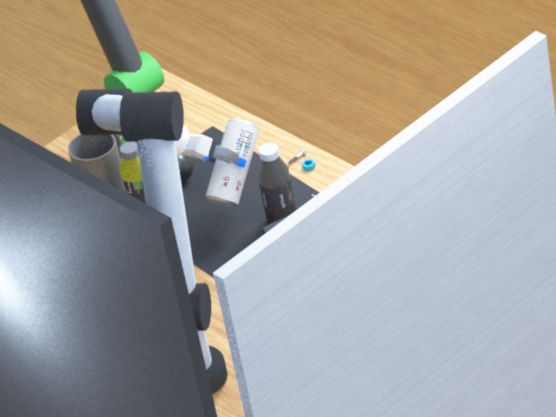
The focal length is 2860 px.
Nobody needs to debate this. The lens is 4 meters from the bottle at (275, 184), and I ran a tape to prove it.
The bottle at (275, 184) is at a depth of 4 meters.
